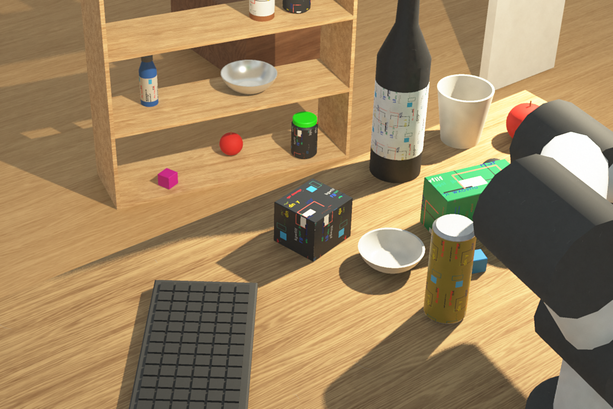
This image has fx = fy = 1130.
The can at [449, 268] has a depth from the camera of 52.6 inches.
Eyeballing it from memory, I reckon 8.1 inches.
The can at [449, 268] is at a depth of 52.6 inches.
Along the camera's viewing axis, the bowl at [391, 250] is 59.2 inches out.
